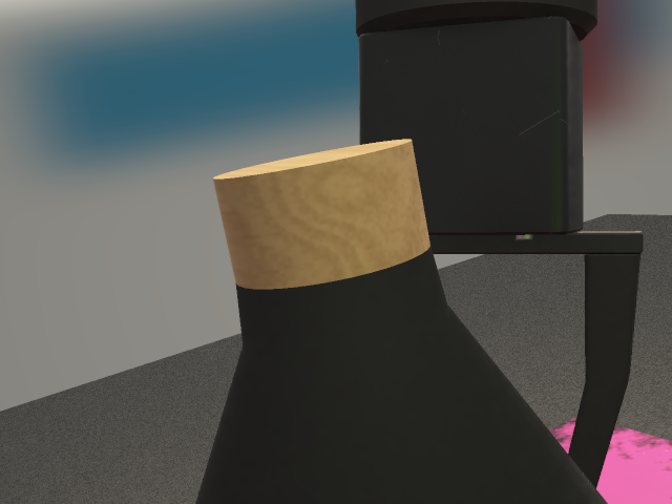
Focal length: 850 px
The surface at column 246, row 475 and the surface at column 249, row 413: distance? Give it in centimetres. 0.8cm.
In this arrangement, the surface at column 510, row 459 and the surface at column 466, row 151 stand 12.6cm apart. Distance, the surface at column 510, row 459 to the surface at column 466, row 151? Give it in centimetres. 12.6cm.
